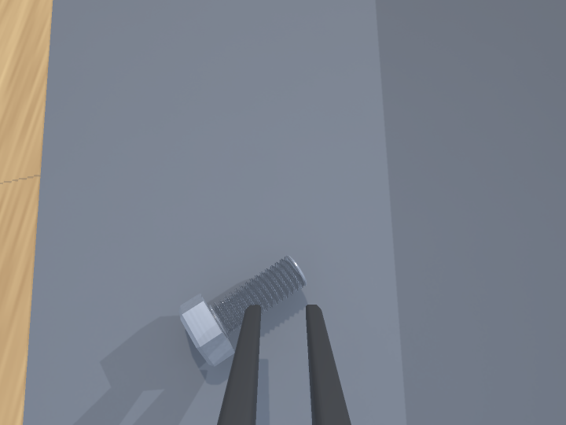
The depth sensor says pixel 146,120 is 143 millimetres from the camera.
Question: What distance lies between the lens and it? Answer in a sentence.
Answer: Pixel 146,120 has a depth from the camera of 143 millimetres.

